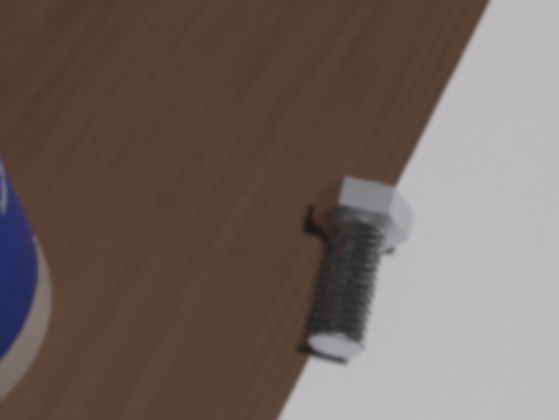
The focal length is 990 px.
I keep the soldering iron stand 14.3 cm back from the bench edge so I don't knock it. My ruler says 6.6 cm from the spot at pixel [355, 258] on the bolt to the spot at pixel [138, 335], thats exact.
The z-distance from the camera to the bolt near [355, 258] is 27.6 cm.
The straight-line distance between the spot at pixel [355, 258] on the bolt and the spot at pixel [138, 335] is 6.6 cm.
